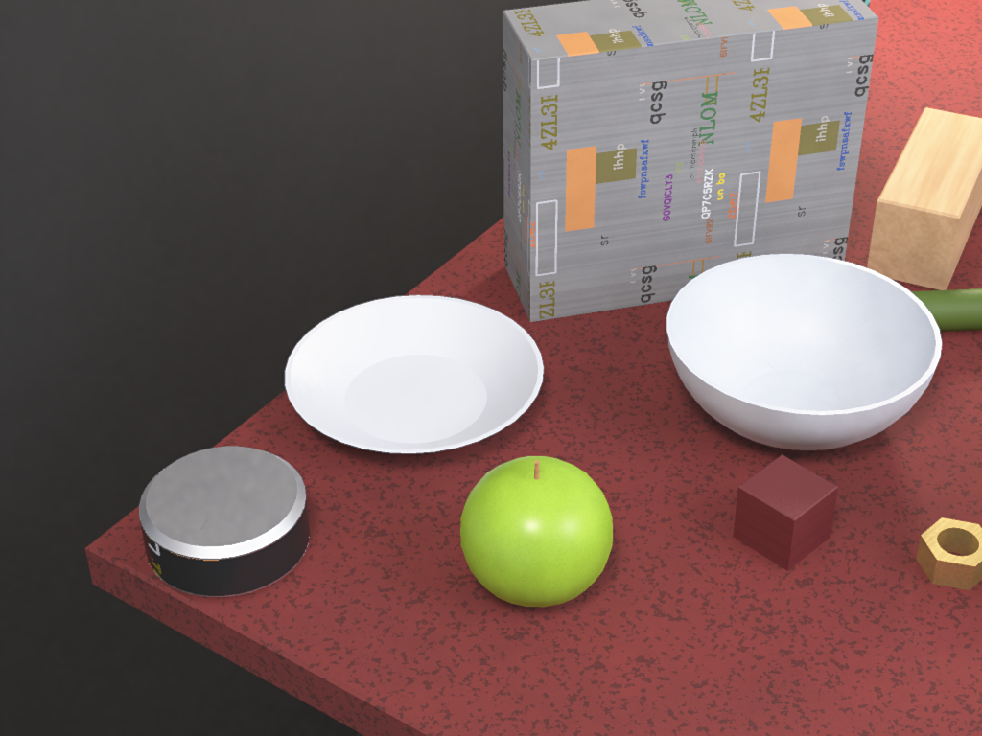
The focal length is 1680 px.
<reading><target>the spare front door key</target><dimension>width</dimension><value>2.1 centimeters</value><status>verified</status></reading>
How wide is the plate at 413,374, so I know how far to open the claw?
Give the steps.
Depth ≈ 95.6 cm
Opposite edges: (285, 374), (542, 374)
Apparent size = 542 − 285 = 257 px
Real size = depth × apparent size ÷ focal length = 95.6 × 257 ÷ 1680 = 14.6 cm
